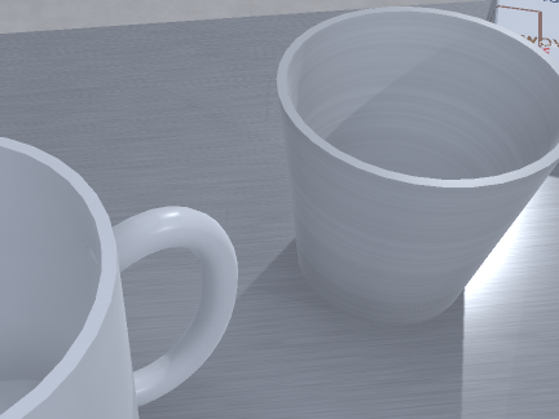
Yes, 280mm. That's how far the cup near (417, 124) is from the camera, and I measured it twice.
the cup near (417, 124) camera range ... 280mm.
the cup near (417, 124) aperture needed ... 85mm.
